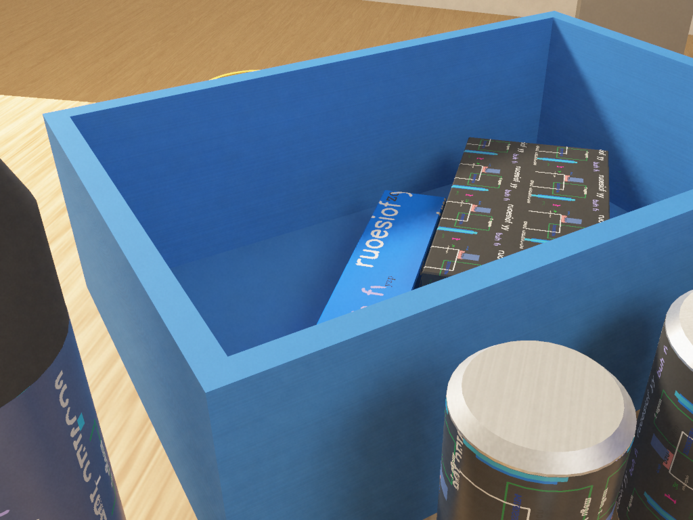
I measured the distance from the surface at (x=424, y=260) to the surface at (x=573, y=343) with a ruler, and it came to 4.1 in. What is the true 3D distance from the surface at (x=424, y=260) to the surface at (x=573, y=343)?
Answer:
I get 4.1 in.
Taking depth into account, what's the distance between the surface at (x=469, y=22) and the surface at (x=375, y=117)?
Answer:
107.1 in
